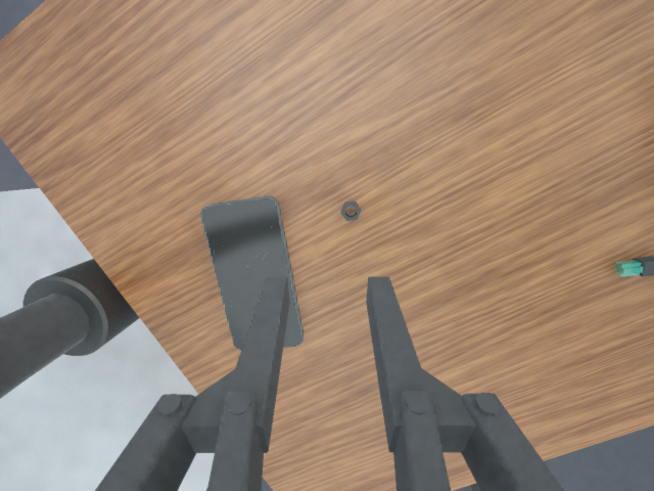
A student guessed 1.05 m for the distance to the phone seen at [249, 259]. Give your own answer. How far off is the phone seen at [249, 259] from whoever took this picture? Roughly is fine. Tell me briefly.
The depth is 0.29 m.
